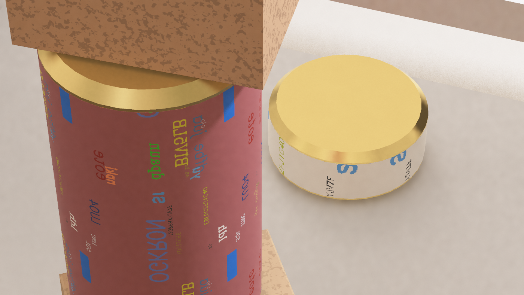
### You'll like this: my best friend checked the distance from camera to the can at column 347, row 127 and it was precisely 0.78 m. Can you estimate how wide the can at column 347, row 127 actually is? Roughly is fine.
0.08 m

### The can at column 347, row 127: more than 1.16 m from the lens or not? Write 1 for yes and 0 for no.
0

